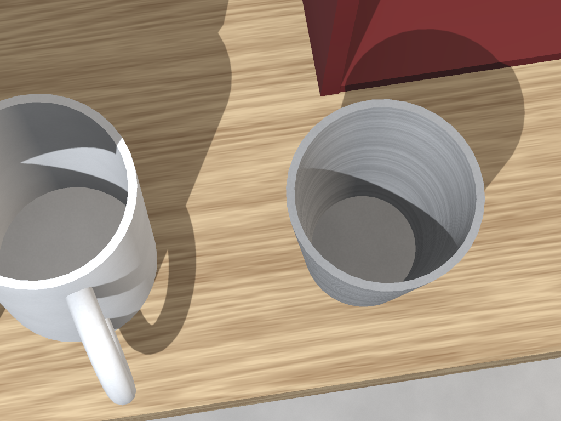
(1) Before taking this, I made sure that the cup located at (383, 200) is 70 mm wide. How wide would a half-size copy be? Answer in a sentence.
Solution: It works out to 35 mm.
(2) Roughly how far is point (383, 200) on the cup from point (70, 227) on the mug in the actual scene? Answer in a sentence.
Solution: The straight-line distance between point (383, 200) on the cup and point (70, 227) on the mug is 130 mm.
